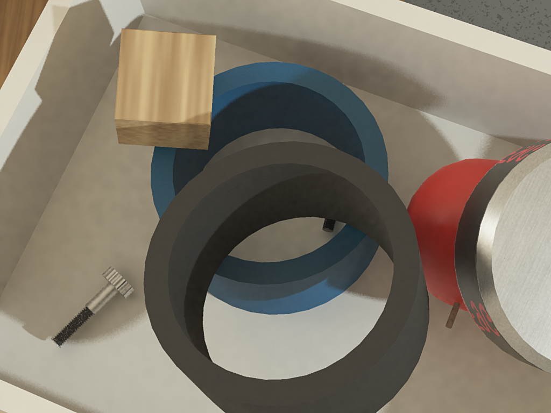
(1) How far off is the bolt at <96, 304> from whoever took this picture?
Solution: about 468 millimetres
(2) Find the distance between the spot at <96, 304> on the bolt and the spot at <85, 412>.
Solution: about 45 millimetres
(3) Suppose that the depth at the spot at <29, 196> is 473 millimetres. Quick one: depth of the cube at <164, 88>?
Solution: about 415 millimetres
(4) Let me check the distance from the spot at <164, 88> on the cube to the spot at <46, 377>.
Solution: about 138 millimetres
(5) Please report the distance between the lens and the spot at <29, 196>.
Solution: 473 millimetres
